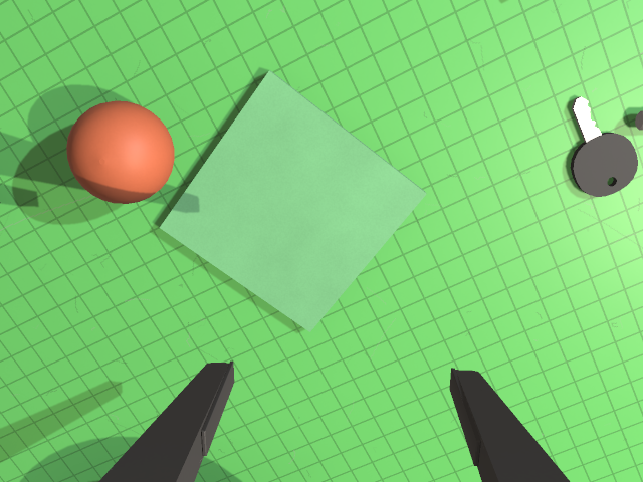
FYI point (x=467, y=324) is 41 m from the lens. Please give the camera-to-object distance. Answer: I think there's been a mix-up: it looks like 0.26 m, not 41 m.
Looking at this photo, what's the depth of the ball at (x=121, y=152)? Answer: approx. 0.2 m
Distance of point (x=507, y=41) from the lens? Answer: approx. 0.223 m
